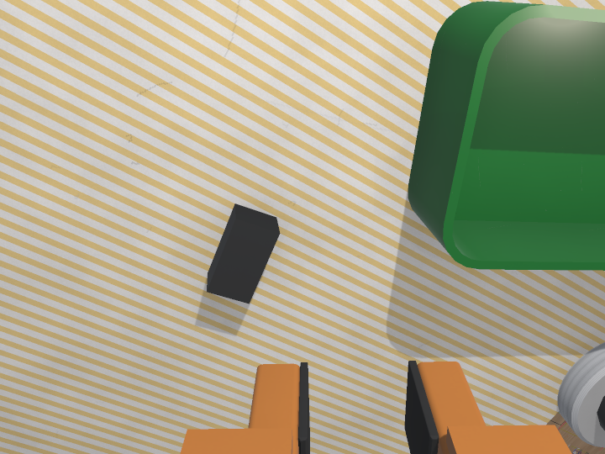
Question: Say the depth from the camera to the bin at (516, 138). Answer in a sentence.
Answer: It's about 29.2 cm away.

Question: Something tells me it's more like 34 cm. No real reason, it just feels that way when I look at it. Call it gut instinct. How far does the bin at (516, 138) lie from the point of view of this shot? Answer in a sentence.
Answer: I'd say 29.2 cm.

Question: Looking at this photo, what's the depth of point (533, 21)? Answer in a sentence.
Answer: Point (533, 21) sits about 26.6 cm away.

